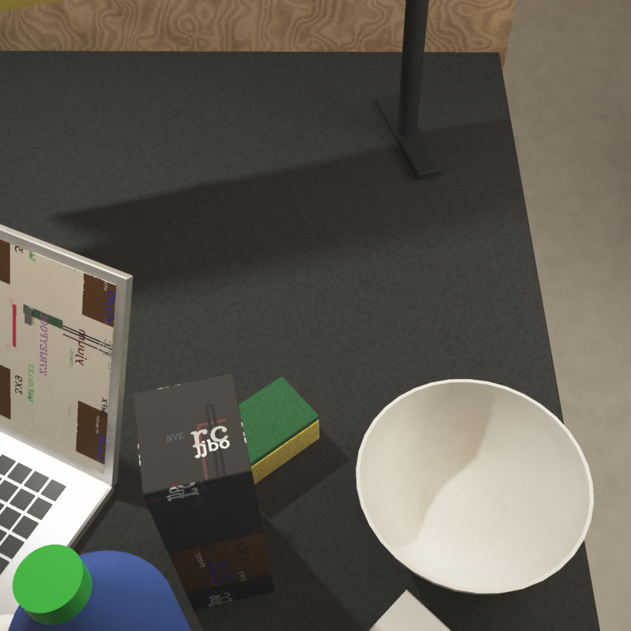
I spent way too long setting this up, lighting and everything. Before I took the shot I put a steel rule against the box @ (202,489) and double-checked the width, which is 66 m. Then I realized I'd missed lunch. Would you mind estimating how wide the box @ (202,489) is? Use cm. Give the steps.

66 m can't be right, so I'll go by the picture.
Depth ≈ 48.8 cm
Edge pixels: (147, 505), (253, 484)
Span in the image = √((253 - 147)² + (505 - 484)²) = 108 px
Focal length ≈ 790 px
True span = depth · span in the image / focal length = 48.8 · 108 / 790 = 6.7 cm
